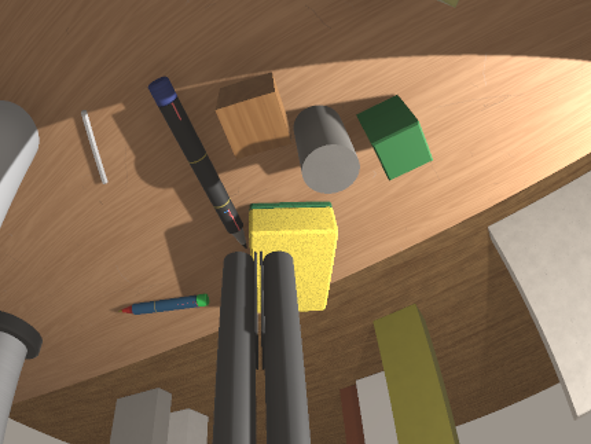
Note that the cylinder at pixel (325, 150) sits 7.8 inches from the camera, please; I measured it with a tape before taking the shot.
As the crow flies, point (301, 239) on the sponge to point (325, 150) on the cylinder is 3.3 inches.
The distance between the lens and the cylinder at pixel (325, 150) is 7.8 inches.
